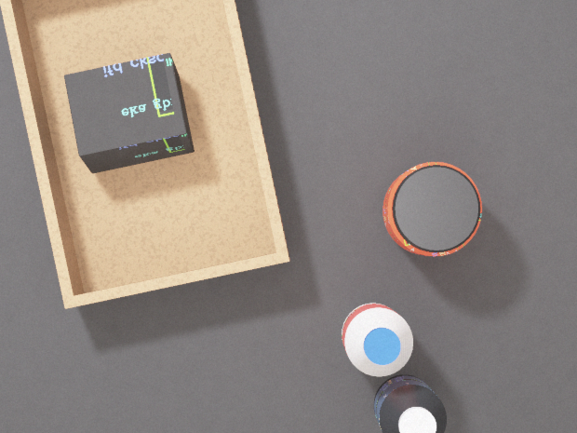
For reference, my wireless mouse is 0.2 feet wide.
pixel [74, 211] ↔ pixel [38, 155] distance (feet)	0.3
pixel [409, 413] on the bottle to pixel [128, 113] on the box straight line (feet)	1.2
